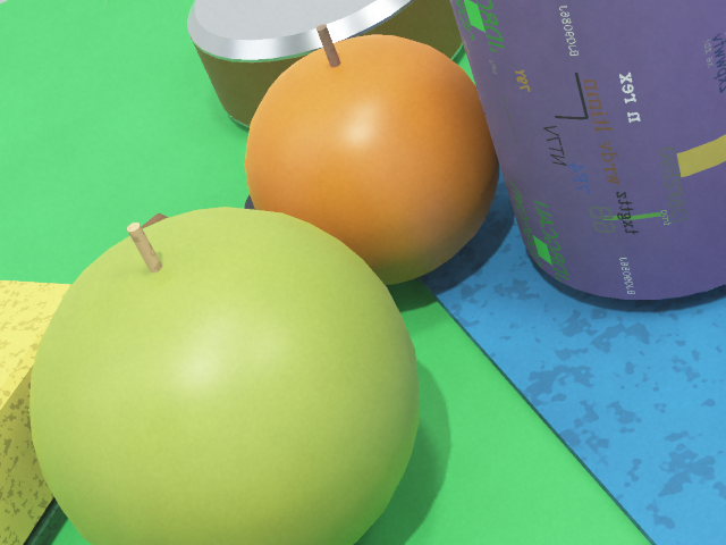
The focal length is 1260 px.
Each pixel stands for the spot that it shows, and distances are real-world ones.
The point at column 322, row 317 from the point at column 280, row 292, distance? 1 cm
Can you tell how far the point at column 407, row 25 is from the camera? 36 cm
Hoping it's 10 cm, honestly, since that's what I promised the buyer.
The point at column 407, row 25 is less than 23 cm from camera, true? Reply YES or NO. NO
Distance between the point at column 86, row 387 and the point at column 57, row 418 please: 1 cm
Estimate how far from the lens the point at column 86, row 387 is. 22 cm
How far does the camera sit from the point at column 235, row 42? 37 cm
